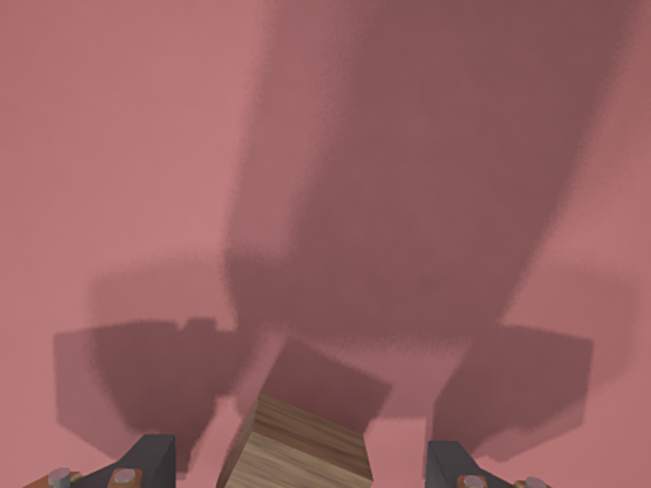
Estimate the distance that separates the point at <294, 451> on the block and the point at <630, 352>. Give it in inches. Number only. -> 4.2
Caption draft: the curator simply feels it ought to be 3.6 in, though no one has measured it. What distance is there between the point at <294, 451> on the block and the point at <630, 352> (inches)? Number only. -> 4.2
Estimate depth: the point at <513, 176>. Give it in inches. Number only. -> 5.2
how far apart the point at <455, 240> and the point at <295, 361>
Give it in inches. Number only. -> 2.3
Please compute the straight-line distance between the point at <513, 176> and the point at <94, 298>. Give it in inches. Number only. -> 4.9
